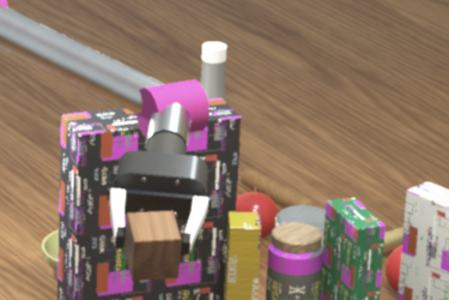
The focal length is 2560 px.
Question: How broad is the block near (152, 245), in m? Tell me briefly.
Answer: The block near (152, 245): about 0.05 m.

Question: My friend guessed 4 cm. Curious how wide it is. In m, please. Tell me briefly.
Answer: Approximately 0.05 m.

